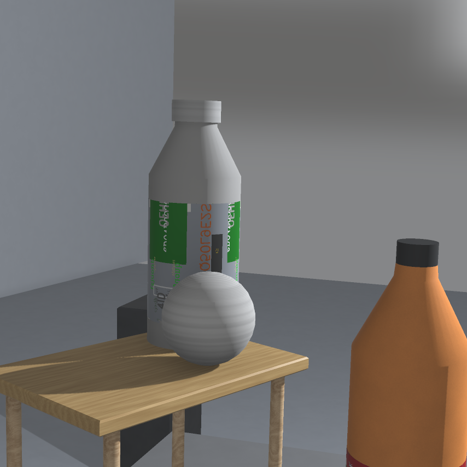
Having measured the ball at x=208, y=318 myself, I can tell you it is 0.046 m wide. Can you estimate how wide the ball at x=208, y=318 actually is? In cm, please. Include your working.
Physical span = 4.6 cm (from the question)
So the width is 4.6 cm.
